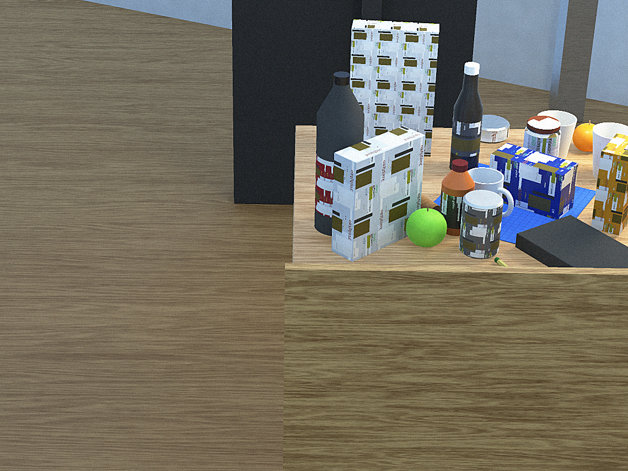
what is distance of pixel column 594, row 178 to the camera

2.74 meters

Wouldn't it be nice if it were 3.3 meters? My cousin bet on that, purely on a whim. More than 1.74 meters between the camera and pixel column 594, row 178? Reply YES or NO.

YES

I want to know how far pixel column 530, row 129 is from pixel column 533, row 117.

0.04 meters

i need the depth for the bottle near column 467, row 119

2.69 meters

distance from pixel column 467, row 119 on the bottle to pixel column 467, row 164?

0.25 meters

